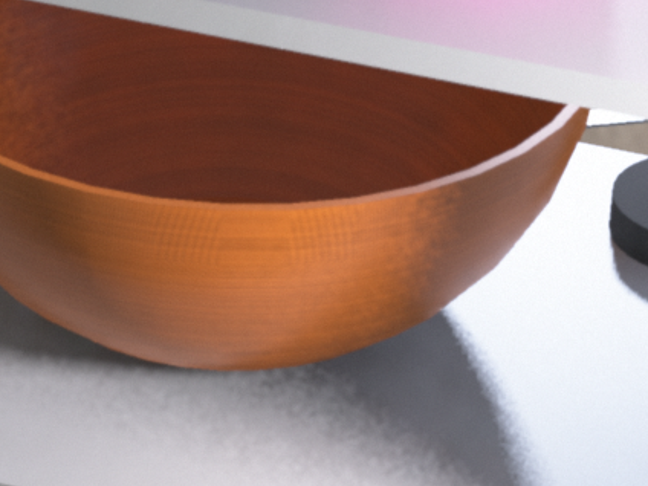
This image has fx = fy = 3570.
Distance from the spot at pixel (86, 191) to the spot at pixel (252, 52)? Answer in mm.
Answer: around 181 millimeters
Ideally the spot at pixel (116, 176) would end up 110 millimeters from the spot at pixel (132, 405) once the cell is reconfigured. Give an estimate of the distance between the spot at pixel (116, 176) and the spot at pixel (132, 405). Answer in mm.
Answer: around 105 millimeters
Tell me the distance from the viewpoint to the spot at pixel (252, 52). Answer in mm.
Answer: around 1046 millimeters
